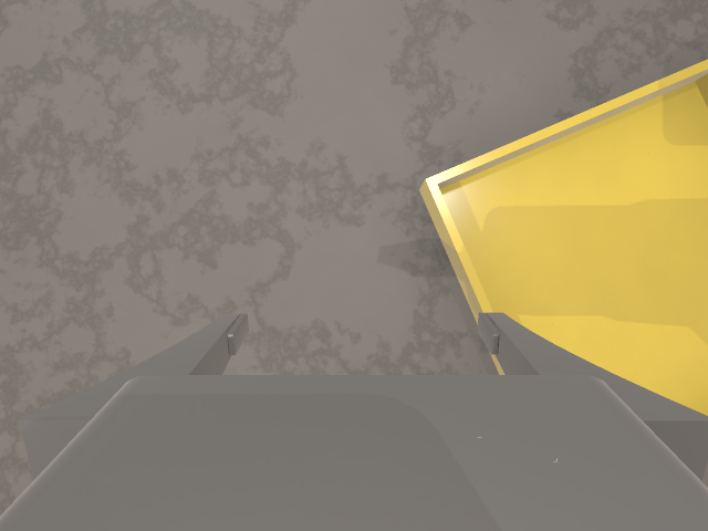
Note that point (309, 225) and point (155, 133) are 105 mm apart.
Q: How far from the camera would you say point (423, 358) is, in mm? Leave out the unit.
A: 243
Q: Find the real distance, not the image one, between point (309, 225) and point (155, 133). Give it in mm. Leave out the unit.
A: 105
